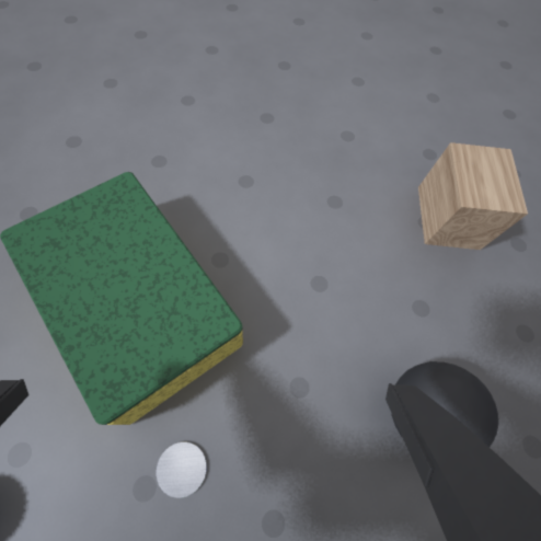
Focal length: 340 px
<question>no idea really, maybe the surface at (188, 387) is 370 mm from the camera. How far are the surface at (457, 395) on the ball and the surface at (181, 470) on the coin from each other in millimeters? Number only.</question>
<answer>124</answer>
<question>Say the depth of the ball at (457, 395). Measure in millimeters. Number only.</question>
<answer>134</answer>
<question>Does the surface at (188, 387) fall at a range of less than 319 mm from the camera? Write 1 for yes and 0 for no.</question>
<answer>1</answer>
